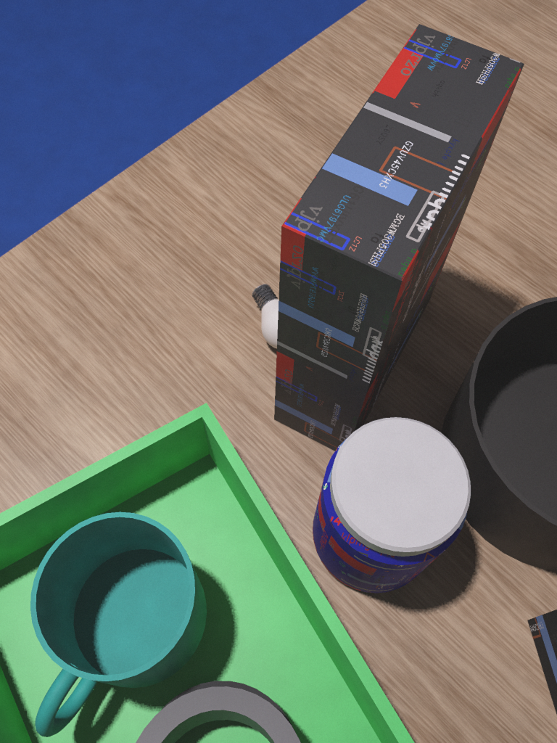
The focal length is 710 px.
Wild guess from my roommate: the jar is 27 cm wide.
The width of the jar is 8 cm.
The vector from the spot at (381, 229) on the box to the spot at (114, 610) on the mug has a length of 31 cm.
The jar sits 39 cm from the camera.
